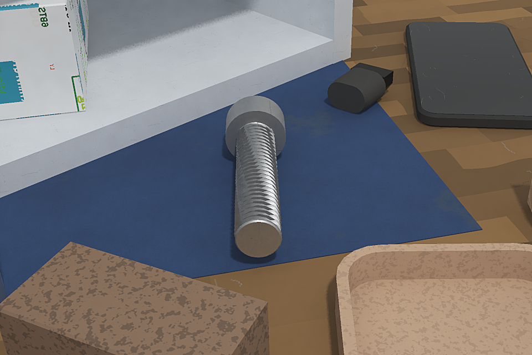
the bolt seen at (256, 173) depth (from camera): 31.4 cm
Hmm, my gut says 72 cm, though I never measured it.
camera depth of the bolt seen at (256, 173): 31.4 cm
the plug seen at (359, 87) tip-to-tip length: 4 cm
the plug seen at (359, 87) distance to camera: 40.5 cm
